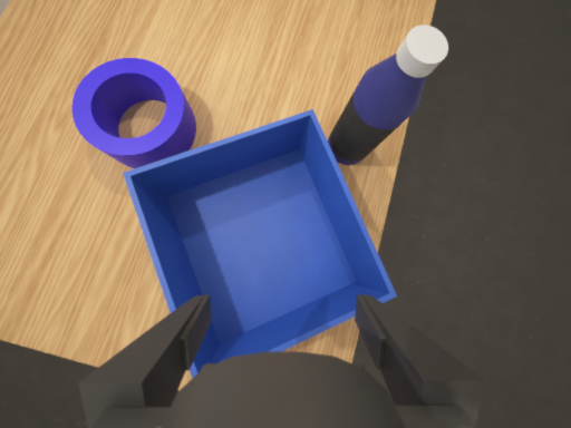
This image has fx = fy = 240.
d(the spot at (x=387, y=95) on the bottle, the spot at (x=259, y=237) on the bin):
19 cm
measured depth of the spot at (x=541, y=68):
141 cm
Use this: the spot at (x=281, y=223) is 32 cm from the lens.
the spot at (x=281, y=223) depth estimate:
32 cm
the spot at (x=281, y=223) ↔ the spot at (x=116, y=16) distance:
39 cm
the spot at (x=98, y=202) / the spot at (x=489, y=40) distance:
228 cm
